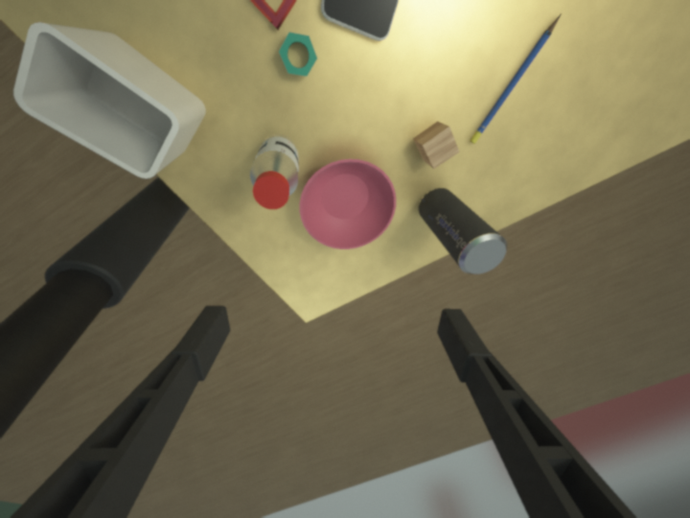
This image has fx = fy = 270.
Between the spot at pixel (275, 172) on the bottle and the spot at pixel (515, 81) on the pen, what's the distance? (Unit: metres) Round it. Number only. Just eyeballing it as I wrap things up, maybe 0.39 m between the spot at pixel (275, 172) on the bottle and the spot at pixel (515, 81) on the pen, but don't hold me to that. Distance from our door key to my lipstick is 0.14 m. 0.29
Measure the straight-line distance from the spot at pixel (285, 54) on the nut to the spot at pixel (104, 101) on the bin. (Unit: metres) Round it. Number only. 0.19
